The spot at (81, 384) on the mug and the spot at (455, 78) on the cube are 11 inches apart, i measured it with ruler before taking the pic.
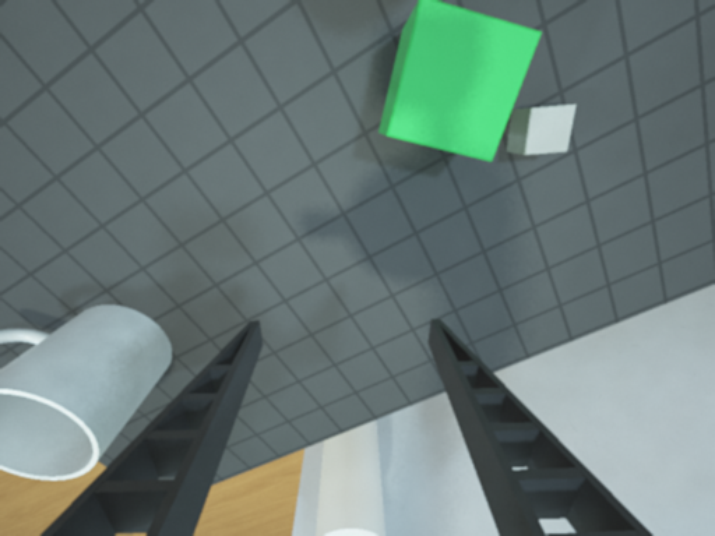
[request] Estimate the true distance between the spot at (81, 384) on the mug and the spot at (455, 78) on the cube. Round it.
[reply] 11 inches.
